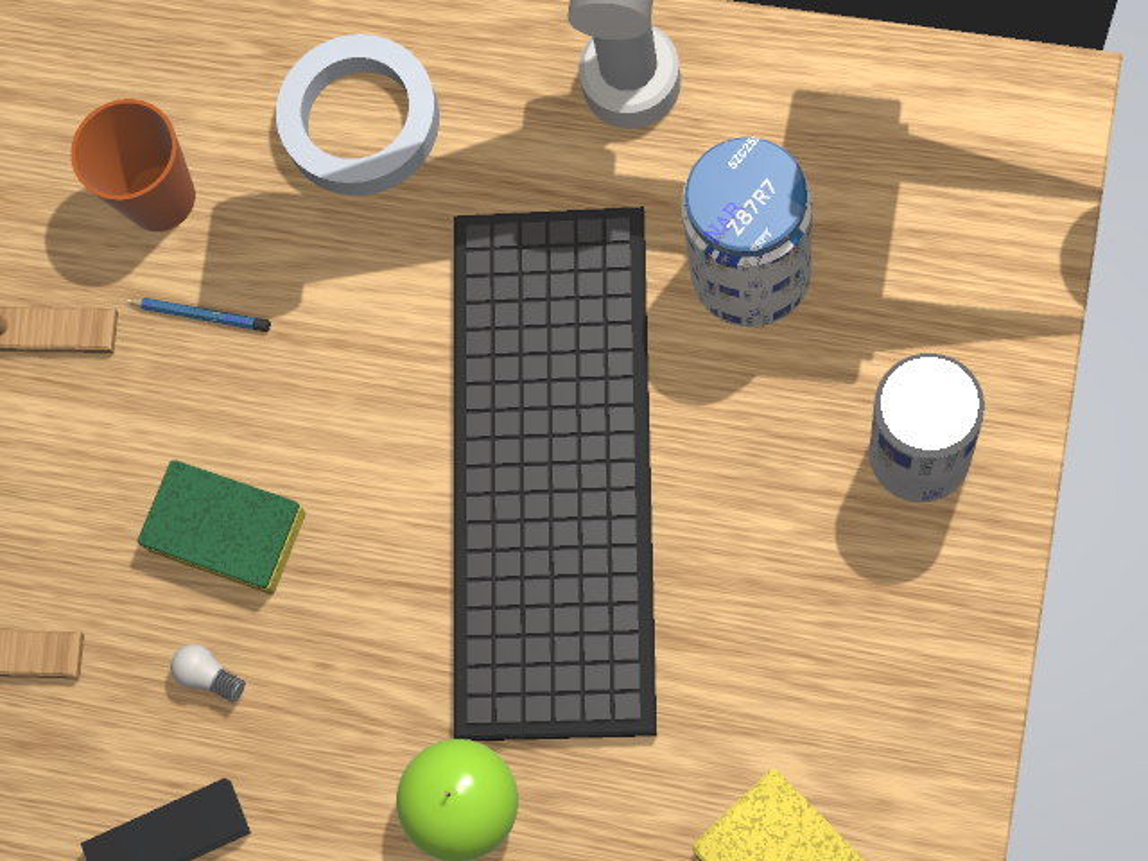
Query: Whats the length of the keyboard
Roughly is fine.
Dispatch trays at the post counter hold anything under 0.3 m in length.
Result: 0.4 m
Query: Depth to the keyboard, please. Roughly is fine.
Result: 1.5 m
